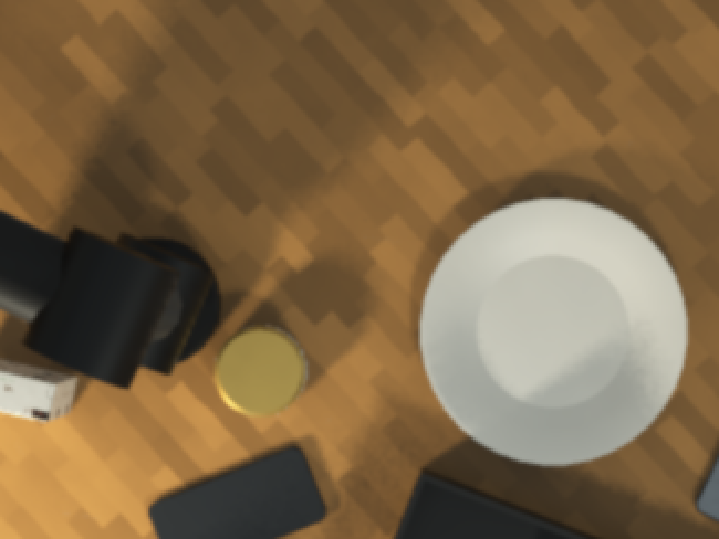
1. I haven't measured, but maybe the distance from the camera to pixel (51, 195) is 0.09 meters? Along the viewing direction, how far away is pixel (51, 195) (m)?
Approximately 2.8 meters
